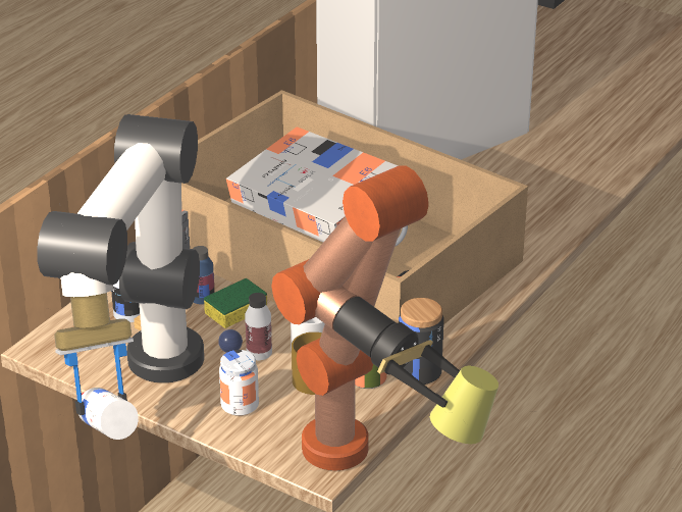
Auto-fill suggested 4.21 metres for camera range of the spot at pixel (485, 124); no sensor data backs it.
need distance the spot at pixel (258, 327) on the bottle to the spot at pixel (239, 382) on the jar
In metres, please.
0.16

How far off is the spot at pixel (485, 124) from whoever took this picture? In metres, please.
3.67

